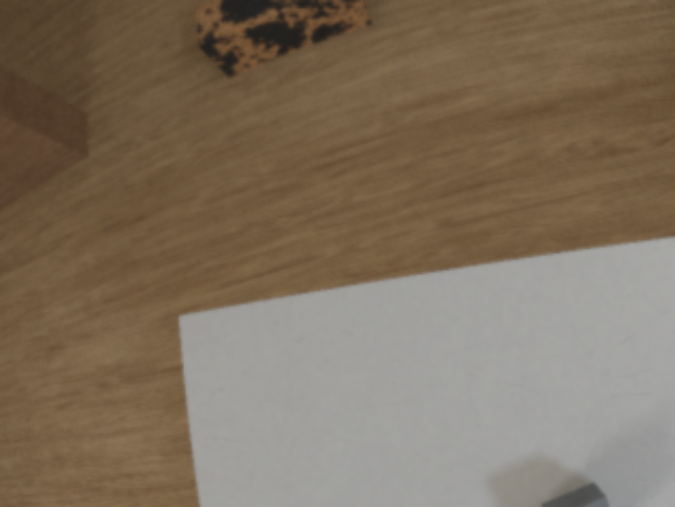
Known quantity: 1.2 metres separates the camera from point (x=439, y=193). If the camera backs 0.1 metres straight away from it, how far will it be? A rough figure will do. That would be 1.3 metres.
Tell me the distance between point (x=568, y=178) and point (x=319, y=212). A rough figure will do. Going straight from point (x=568, y=178) to point (x=319, y=212) covers 0.6 metres.
